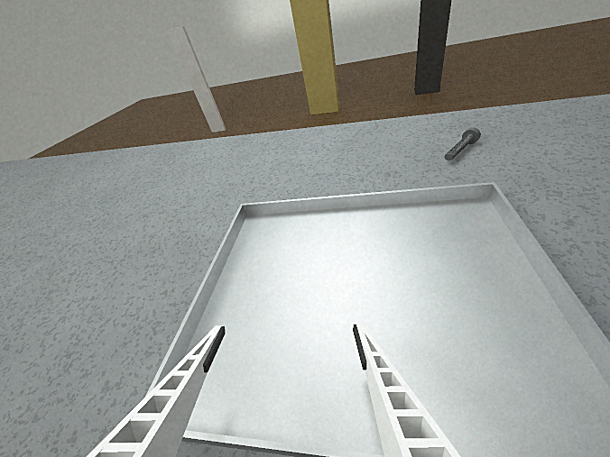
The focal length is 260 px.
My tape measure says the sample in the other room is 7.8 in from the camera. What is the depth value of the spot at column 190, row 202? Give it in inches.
11.5 in
